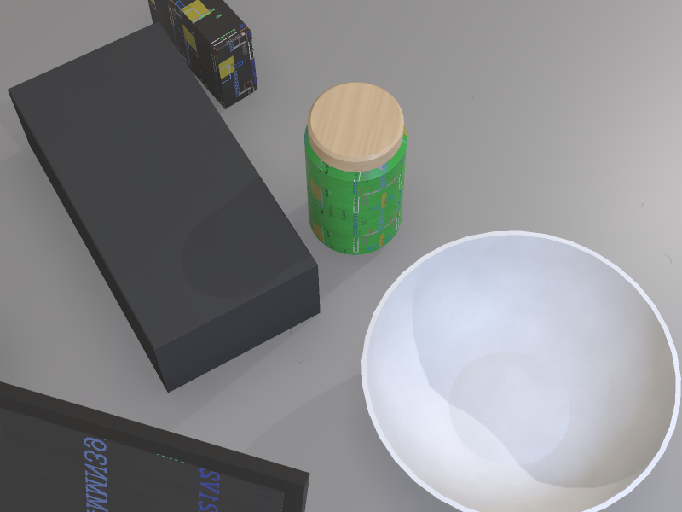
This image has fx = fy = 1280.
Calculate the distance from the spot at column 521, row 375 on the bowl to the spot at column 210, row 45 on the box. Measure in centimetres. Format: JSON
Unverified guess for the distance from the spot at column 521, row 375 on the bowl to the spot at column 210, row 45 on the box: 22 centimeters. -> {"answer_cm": 30.1}
